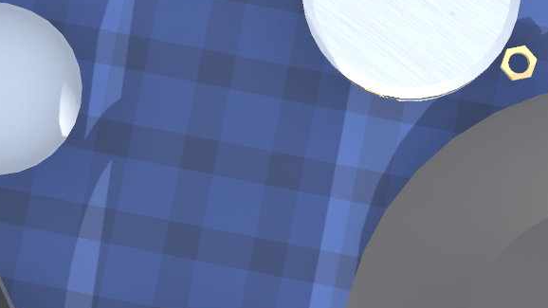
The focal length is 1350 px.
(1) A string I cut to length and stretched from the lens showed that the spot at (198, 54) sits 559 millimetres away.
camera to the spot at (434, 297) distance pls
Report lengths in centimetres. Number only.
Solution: 54.1
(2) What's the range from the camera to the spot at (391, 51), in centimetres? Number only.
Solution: 51.7
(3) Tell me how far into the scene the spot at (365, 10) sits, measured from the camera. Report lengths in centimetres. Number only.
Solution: 51.8
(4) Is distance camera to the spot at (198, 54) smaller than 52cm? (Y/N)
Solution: N
